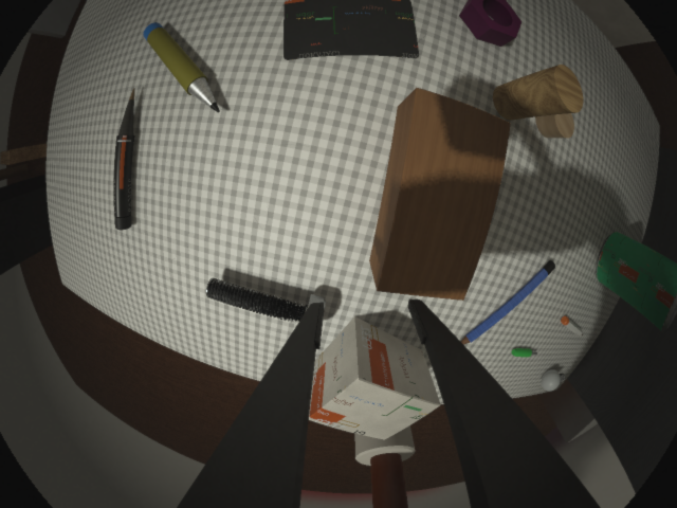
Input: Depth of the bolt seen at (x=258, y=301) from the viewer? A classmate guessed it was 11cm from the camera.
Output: 15cm
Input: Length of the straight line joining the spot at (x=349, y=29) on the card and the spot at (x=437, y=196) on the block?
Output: 12cm
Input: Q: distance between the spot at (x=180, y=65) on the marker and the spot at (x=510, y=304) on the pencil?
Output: 31cm
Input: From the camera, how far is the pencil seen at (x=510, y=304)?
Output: 17cm
